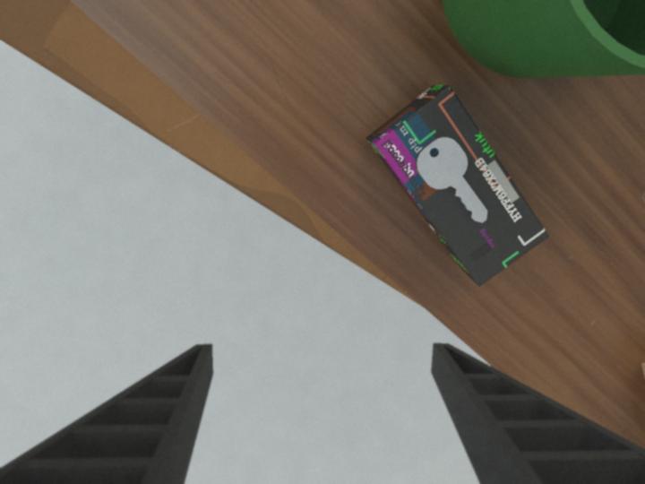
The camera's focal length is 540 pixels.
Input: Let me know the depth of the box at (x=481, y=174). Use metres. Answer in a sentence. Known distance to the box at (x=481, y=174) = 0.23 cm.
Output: It looks closer to 0.233 m, so I'd double-check that 0.23 cm.
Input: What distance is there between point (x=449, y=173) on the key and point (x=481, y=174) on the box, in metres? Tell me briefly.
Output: Just about 0.016 m.
